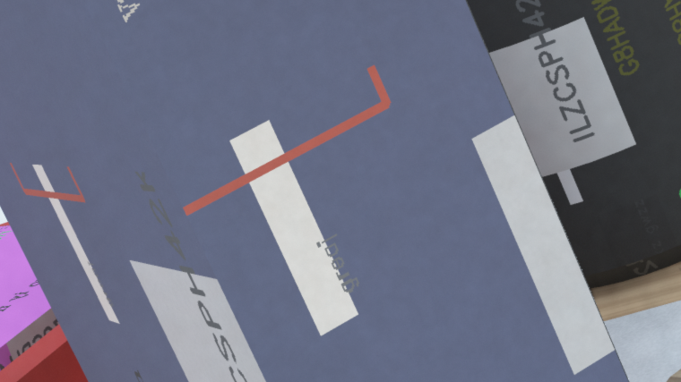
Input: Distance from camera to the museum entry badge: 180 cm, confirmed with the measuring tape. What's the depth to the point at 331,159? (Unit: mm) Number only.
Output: 201
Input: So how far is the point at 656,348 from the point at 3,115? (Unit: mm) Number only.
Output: 215
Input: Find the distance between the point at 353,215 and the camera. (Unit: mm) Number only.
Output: 202
